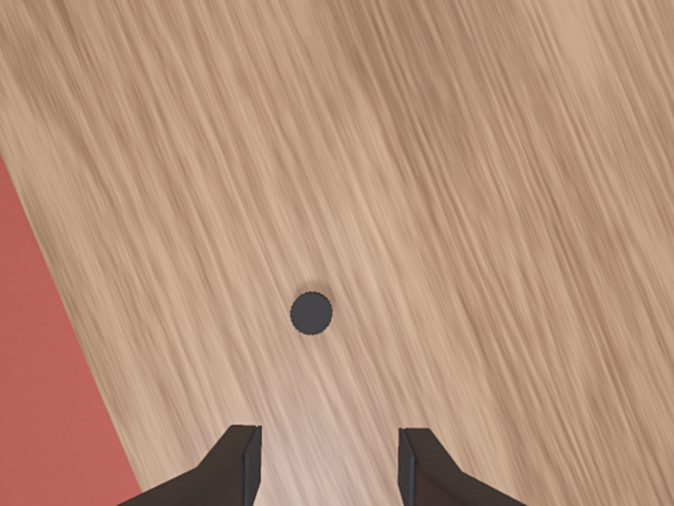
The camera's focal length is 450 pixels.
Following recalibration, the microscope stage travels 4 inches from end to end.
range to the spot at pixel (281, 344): 11.5 inches
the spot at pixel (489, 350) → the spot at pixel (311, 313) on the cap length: 4.6 inches
